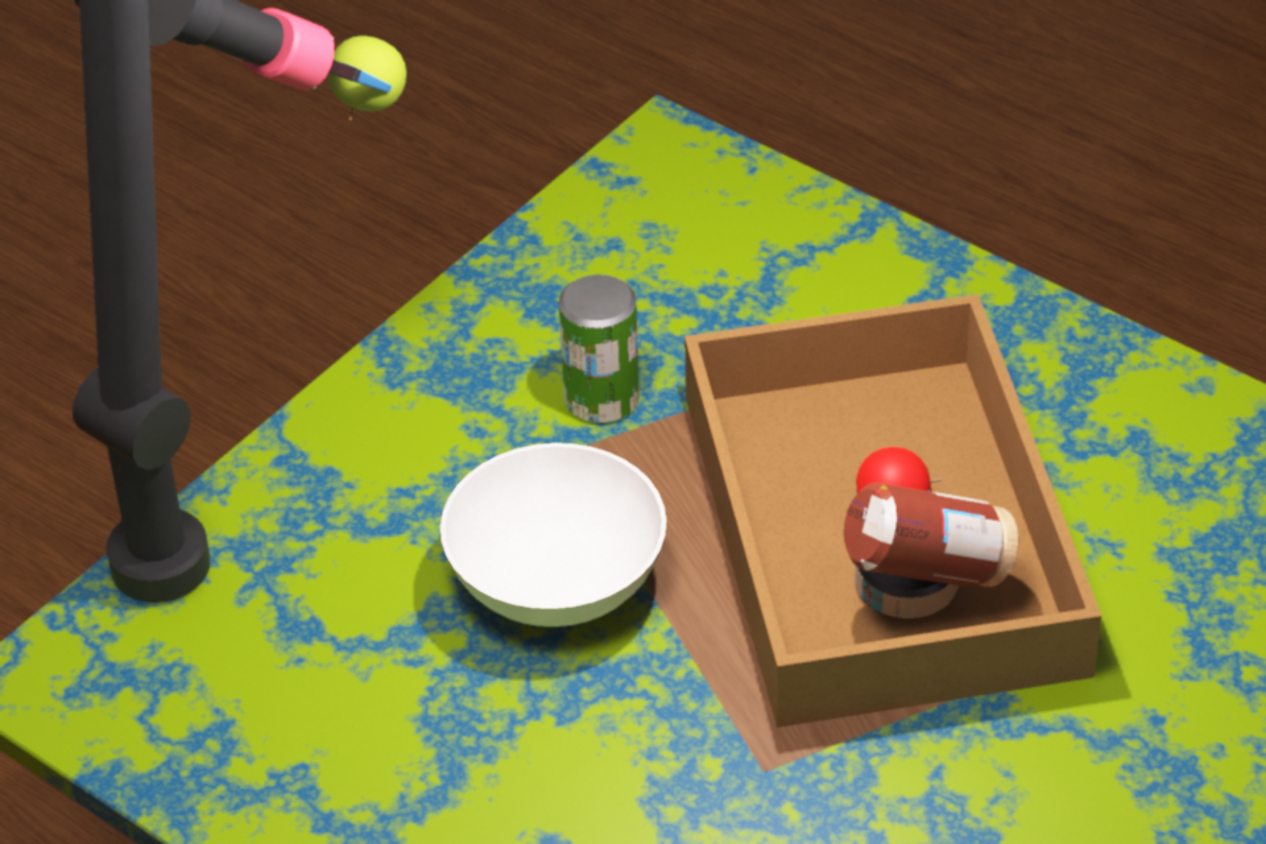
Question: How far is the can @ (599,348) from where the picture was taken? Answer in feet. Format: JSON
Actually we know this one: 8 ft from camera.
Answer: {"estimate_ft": 8}

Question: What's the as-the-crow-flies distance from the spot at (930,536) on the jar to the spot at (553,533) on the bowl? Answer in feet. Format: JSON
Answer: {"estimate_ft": 1}

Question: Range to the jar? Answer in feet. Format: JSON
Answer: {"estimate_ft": 7}

